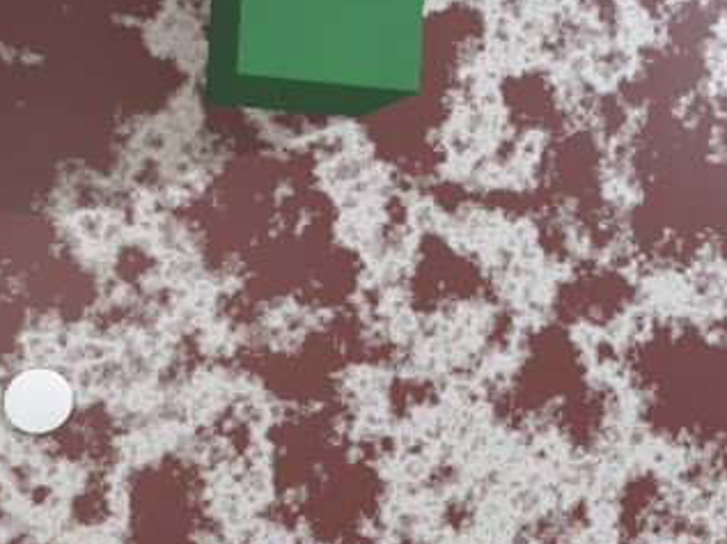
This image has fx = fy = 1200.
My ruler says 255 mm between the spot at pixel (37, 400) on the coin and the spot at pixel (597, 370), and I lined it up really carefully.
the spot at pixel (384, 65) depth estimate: 444 mm
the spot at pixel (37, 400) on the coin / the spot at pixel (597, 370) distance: 255 mm
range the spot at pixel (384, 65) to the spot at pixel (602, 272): 183 mm
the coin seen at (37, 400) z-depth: 507 mm
